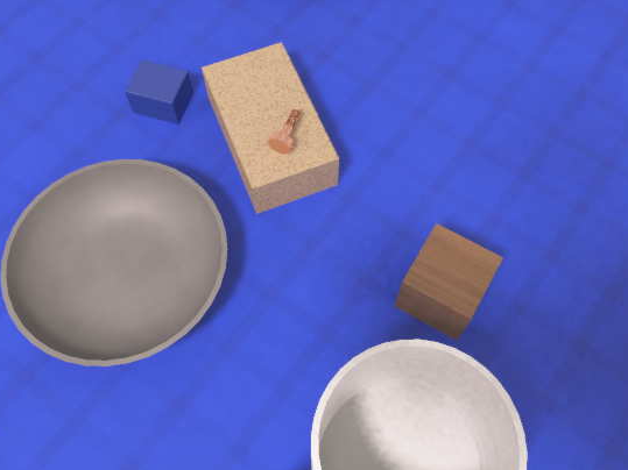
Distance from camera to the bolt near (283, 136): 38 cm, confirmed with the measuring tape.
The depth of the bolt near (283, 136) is 38 cm.
